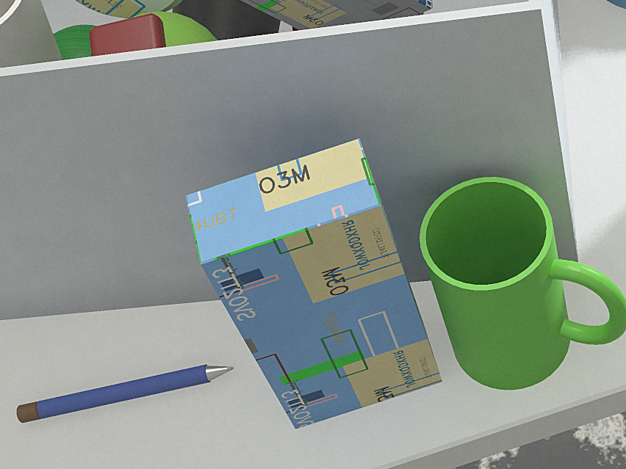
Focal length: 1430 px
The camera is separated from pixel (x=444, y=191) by 73.5 centimetres.
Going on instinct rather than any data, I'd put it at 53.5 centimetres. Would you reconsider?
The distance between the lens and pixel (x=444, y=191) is 73.5 centimetres.
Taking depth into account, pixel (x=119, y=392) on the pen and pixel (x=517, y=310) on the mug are 24.4 centimetres apart.
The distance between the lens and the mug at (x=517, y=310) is 69.5 centimetres.
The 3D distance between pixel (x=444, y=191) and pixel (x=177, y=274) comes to 17.1 centimetres.
